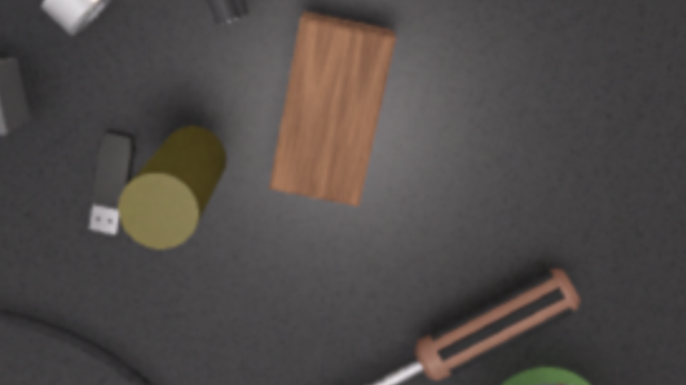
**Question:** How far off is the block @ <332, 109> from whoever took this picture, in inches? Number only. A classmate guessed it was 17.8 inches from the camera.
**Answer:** 13.8

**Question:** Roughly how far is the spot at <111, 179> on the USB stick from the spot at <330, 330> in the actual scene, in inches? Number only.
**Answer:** 4.8

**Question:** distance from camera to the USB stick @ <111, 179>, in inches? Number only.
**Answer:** 14.9

